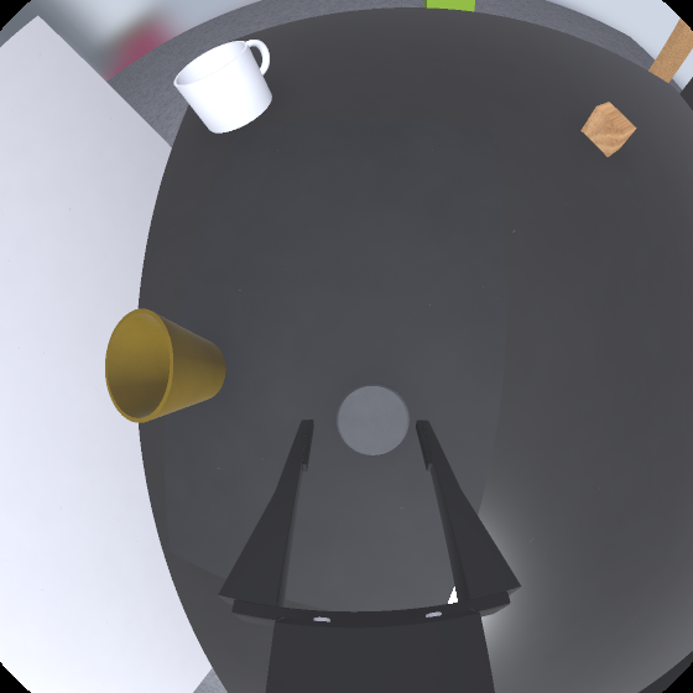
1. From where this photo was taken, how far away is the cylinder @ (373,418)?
It's 0.182 meters away.
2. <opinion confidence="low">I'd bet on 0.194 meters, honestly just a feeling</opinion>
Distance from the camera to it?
Its depth is about 0.182 meters.
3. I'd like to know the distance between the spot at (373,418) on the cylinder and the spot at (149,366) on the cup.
My estimate is 0.177 meters.
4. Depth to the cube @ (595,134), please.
I'd estimate 0.181 meters.
